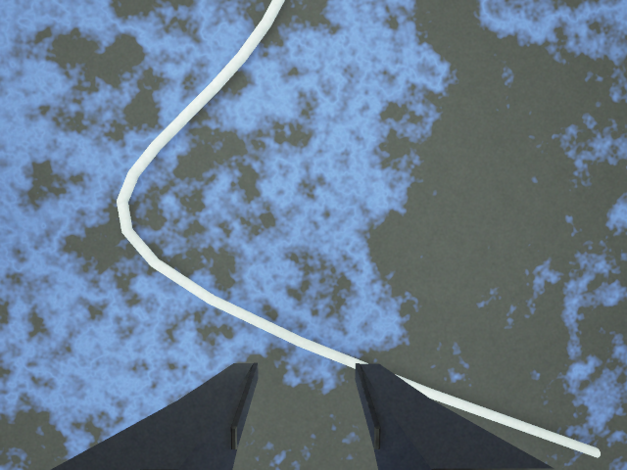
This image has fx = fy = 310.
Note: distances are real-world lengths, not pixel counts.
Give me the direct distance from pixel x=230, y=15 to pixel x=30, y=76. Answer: 93 millimetres.
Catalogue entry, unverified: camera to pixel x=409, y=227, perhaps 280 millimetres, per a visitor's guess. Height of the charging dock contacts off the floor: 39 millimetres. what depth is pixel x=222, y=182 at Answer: 145 millimetres.
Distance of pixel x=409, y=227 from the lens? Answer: 151 millimetres.
